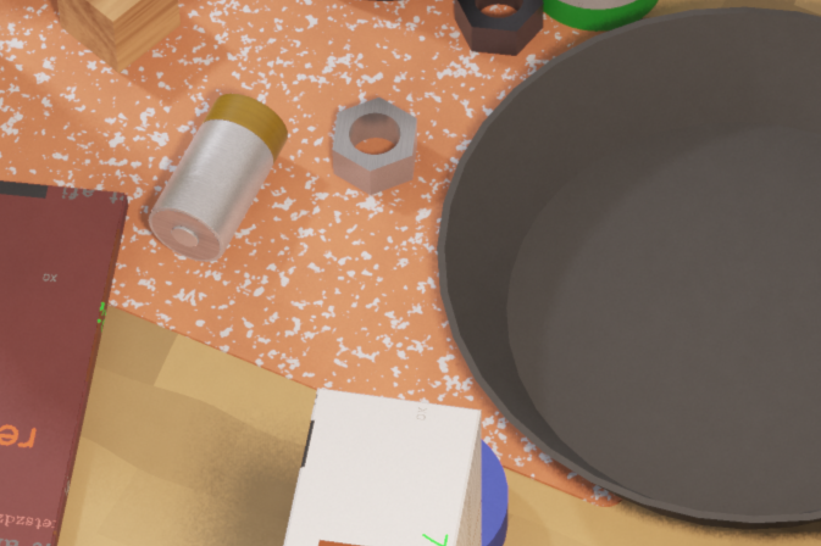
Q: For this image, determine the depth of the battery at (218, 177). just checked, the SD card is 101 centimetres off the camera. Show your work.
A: True size ≈ 6.8 cm
Edge pixels: (176, 251), (261, 103)
Size in the image = √((261 - 176)² + (251 - 103)²) = 171 px
Focal length ≈ 4230 px
Distance from the camera = focal length × true size / size in the image = 4230 × 6.8 / 171 = 168.2 cm
